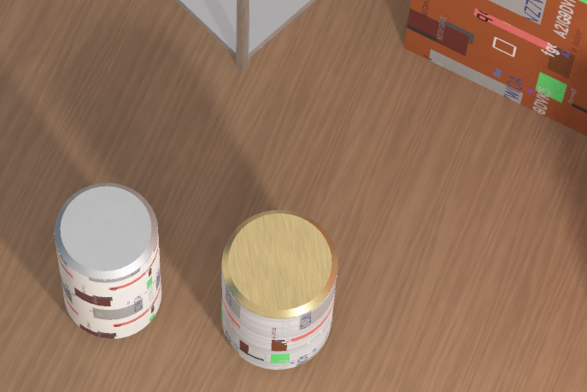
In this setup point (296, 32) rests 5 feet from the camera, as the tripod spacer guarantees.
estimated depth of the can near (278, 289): 4 feet
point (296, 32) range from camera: 5 feet
